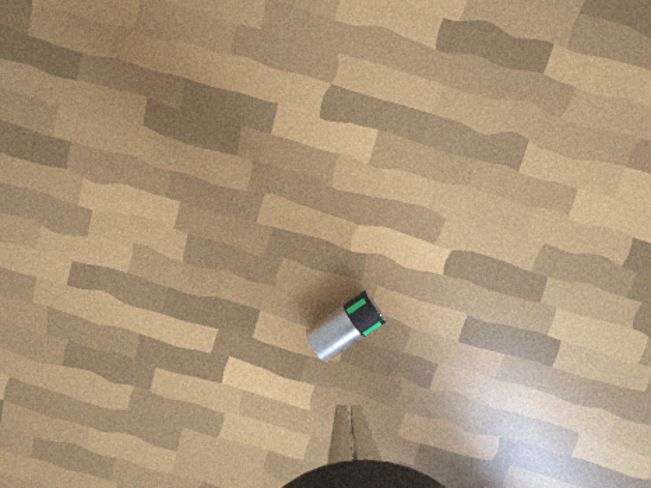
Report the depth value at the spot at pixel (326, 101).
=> 0.235 m
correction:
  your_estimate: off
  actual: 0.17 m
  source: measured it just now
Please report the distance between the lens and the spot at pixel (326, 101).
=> 0.17 m
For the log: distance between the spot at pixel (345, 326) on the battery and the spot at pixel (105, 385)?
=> 0.14 m
